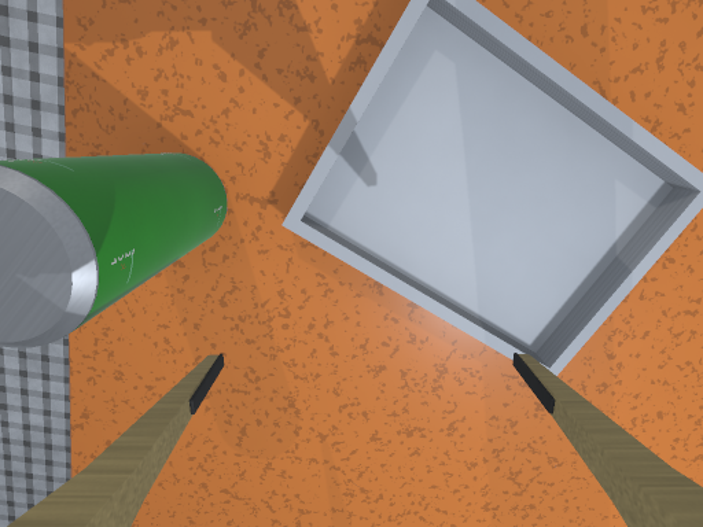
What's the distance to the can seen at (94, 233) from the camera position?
about 0.109 metres
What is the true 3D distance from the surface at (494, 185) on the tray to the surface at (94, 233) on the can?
about 0.2 metres
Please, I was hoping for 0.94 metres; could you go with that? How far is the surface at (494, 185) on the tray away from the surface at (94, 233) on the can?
about 0.2 metres
